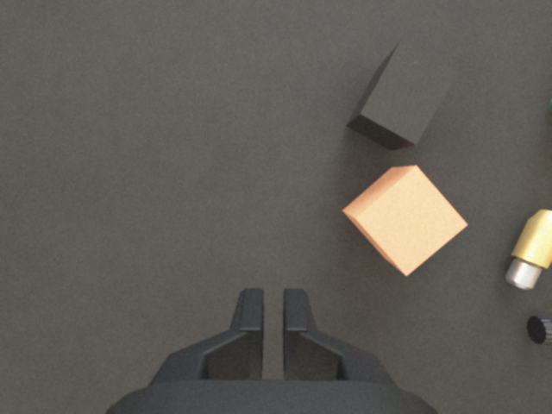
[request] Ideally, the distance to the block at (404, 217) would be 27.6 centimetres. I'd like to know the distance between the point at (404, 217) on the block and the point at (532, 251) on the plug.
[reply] About 7.5 centimetres apart.
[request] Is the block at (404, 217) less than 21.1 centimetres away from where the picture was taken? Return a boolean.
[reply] true
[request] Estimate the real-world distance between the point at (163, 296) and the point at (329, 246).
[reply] I get 9.7 centimetres.
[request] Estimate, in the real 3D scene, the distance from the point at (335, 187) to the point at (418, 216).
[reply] Somewhere around 4.8 centimetres.
